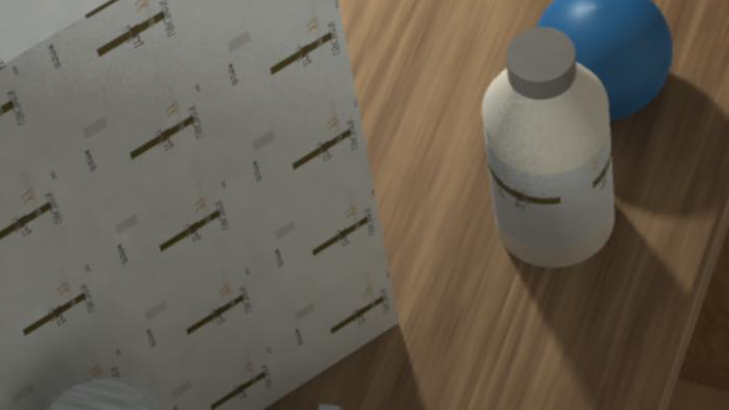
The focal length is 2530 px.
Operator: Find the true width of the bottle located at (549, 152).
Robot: 55 mm
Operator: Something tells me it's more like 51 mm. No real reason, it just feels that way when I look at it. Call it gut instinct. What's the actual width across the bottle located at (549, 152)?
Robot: 55 mm
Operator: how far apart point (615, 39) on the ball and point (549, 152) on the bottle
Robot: 93 mm
